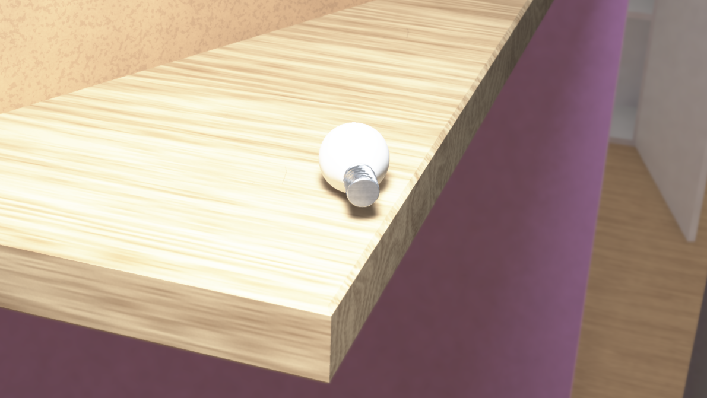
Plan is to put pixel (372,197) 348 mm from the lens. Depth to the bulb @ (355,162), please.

426 mm

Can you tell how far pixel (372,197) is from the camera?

420 mm

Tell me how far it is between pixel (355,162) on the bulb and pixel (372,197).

15 mm

